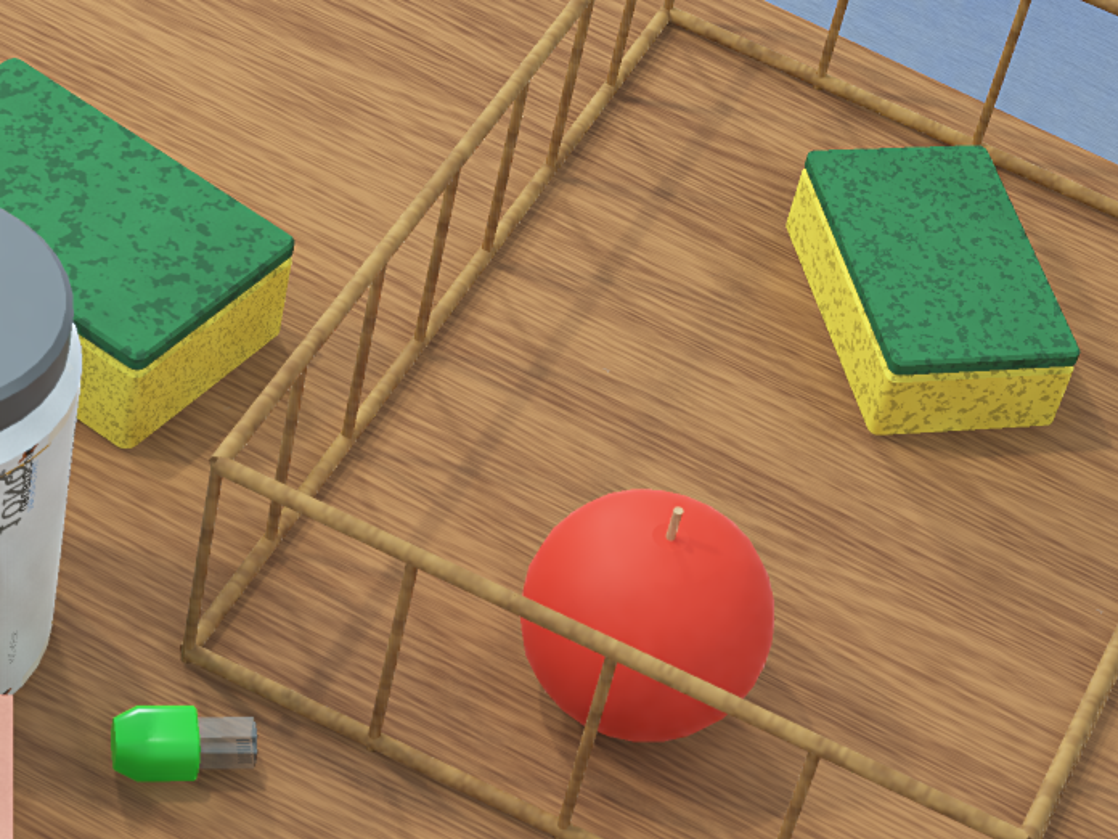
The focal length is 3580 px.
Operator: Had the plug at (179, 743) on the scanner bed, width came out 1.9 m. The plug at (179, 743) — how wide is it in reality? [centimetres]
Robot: About 1.9 centimeters, going by the photo. Is 1.9 m a typo?
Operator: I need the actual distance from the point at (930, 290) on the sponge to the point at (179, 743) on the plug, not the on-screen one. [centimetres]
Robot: It's about 27.7 centimeters.
